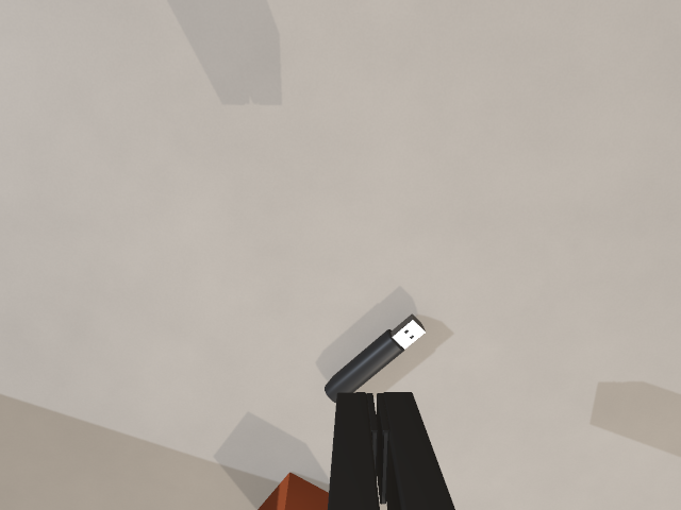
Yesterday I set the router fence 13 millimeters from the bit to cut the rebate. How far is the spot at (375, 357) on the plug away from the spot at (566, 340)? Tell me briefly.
My estimate is 87 millimeters.

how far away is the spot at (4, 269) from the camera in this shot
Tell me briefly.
Its depth is about 174 millimeters.

